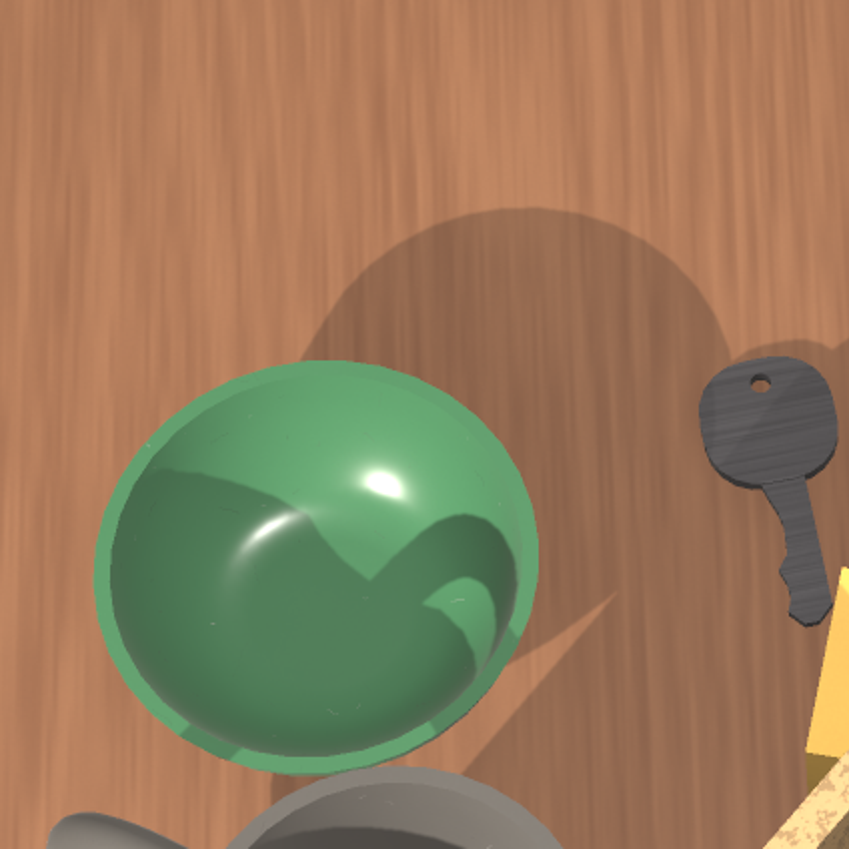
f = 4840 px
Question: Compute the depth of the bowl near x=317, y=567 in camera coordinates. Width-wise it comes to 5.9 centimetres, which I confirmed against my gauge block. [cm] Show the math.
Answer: Real span ≈ 5.9 cm (from the question)
Edge pixels: (162, 722), (472, 412)
Span in pixels = sqrt((472 - 162)^2 + (722 - 412)^2) = 438 px
Depth = focal length * real span / span in pixels = 4840 * 5.9 / 438 = 65.2 cm
